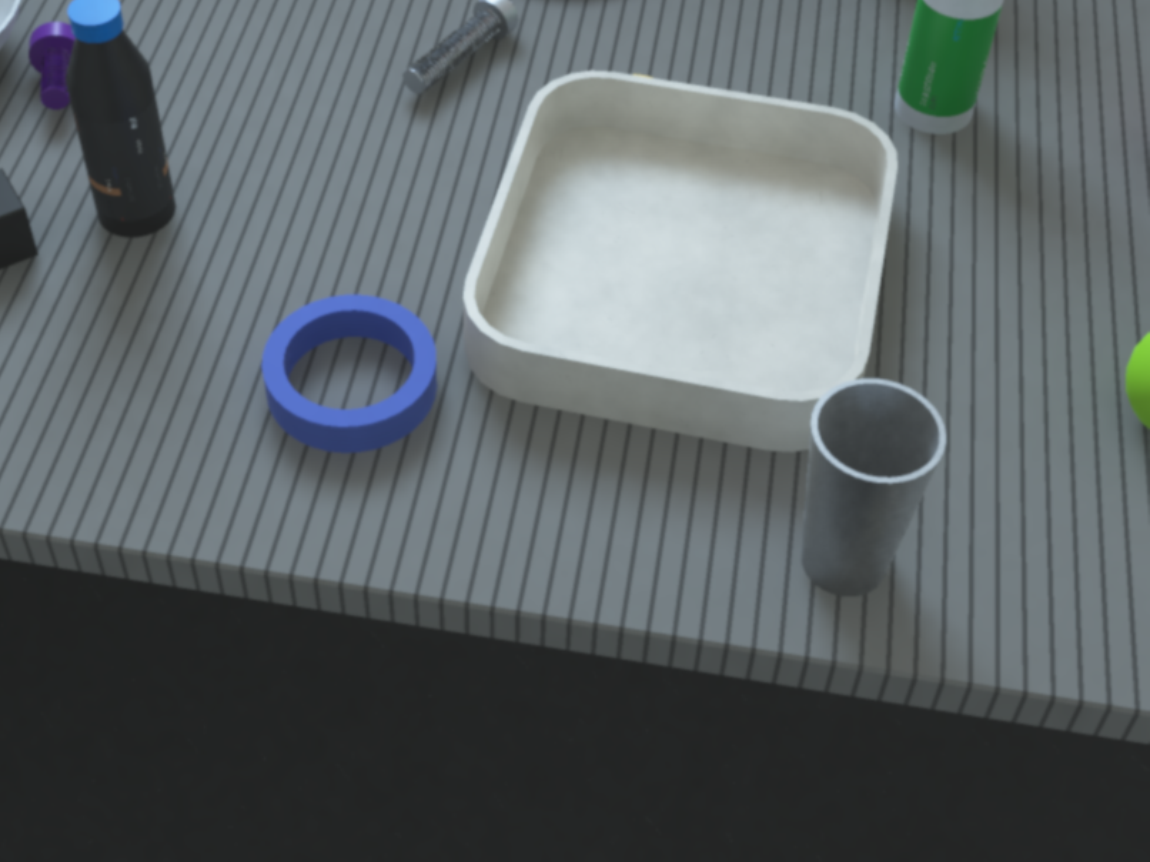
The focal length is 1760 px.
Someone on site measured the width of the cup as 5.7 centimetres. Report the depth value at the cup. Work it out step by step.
Physical span ≈ 5.7 cm (your figure)
Endpoints: (806, 483), (923, 492)
Span in the image = √((923 − 806)² + (492 − 483)²) = 117 px
Depth = focal length × physical span / span in the image = 1760 × 5.7 / 117 = 85.7 cm
